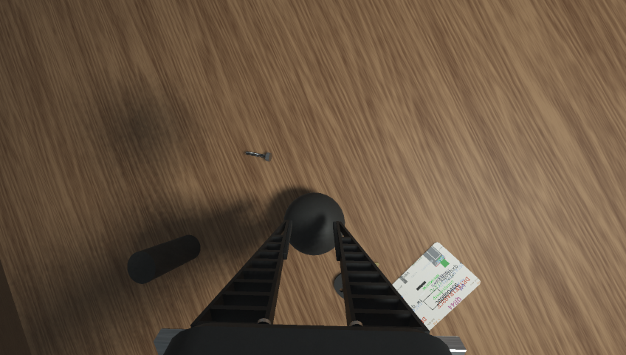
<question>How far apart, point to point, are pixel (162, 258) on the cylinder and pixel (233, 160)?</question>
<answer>11.5 centimetres</answer>
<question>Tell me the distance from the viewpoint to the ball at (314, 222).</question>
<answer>19.1 centimetres</answer>
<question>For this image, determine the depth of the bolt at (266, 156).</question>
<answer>24.7 centimetres</answer>
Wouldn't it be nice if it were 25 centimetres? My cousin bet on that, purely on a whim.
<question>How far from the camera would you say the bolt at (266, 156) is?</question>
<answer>24.7 centimetres</answer>
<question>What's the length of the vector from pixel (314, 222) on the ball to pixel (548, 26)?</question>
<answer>27.8 centimetres</answer>
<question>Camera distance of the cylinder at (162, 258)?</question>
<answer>21.5 centimetres</answer>
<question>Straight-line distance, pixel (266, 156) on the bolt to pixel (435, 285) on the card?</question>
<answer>21.1 centimetres</answer>
